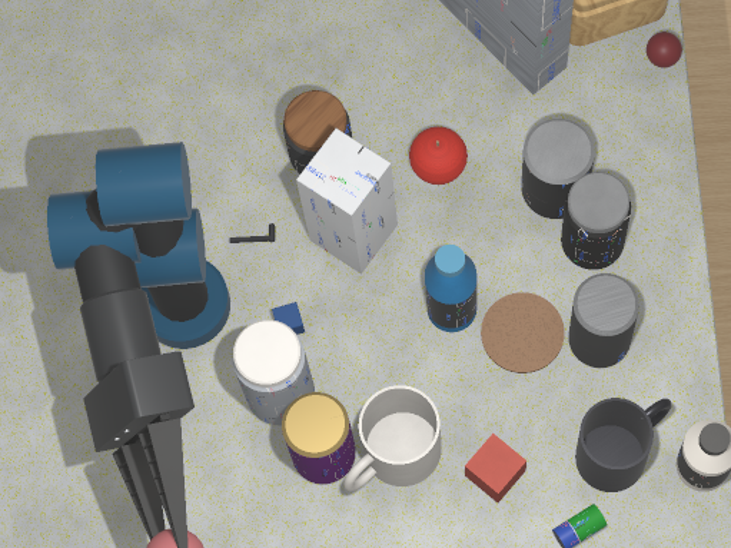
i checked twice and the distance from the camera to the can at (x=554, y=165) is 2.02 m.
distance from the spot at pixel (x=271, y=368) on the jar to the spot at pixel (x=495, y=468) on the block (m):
0.25
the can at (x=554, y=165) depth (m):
2.02
